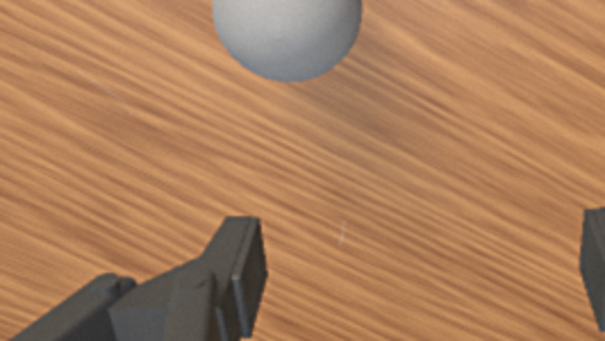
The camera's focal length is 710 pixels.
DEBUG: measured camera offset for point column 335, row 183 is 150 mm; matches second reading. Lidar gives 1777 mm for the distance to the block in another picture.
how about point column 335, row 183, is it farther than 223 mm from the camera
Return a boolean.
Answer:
False
